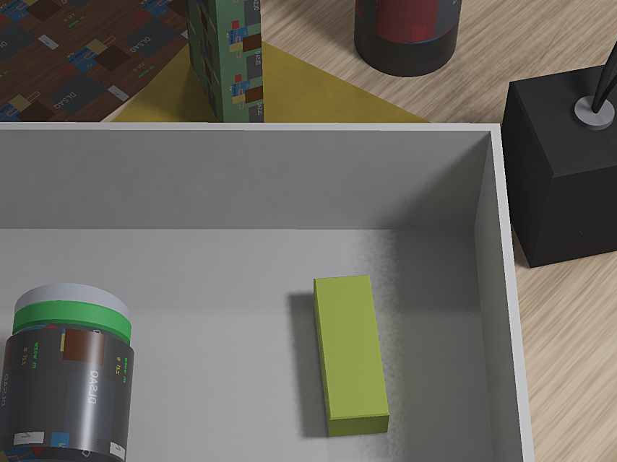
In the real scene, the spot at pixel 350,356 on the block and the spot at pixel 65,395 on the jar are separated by 0.231 m, point to point.
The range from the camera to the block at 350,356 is 0.987 m.
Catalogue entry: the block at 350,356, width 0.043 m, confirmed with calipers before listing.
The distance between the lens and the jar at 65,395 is 0.836 m.
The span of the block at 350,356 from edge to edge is 0.043 m.
